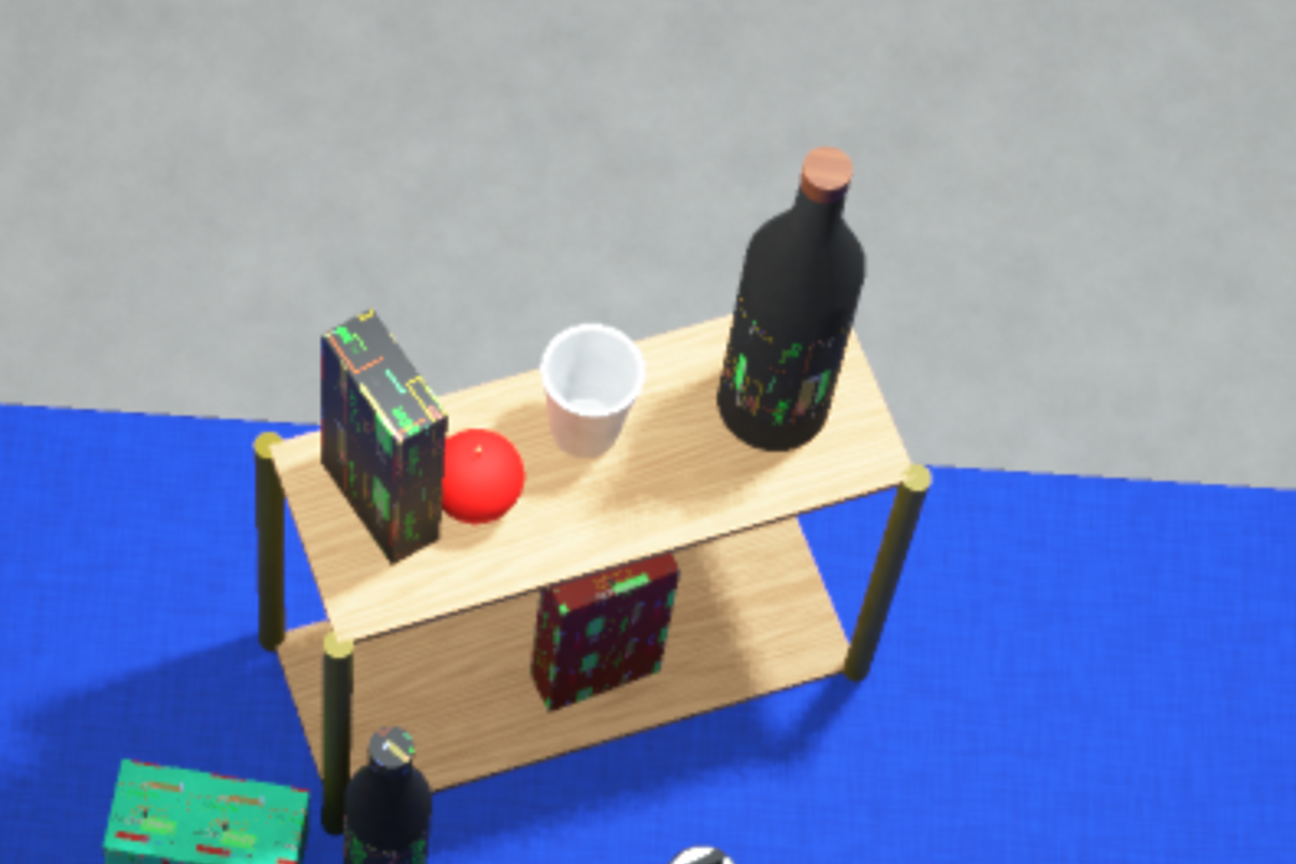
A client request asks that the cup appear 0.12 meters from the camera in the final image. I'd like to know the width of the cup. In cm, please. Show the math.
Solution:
Depth ≈ 258.2 cm
Opposite edges: (548, 391), (636, 391)
Apparent size = 636 − 548 = 88 px
Focal length ≈ 3900 px
Actual size = depth × apparent size / focal length = 258.2 × 88 / 3900 = 5.8 cm
